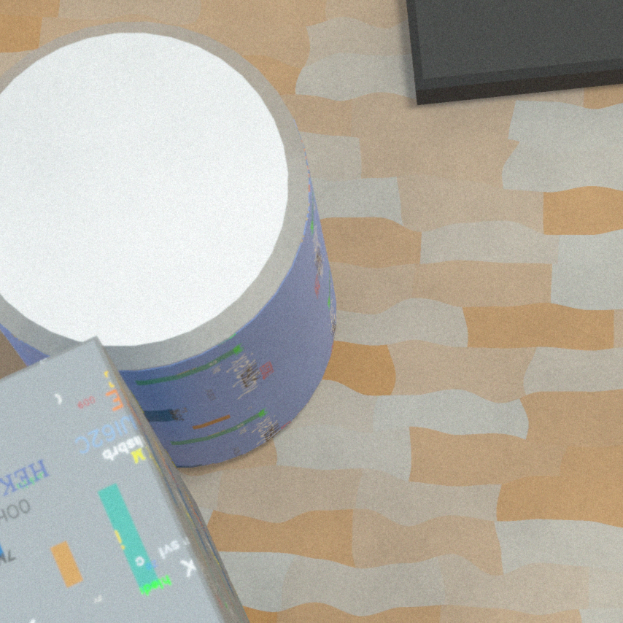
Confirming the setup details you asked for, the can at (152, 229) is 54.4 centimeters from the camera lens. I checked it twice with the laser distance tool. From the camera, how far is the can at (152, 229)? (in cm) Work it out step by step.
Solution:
Depth = 54.4 cm (your figure)
There's nothing to calculate: the depth is 54.4 cm.
